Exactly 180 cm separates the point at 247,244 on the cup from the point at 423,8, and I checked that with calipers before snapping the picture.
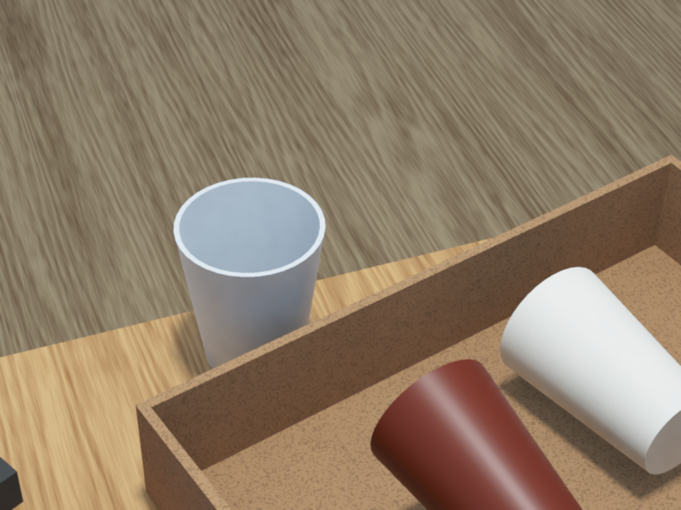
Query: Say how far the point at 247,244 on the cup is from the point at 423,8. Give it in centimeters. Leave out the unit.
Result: 180
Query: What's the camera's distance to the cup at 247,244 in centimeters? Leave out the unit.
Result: 94
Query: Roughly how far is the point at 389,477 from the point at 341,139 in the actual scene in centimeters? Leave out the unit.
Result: 155
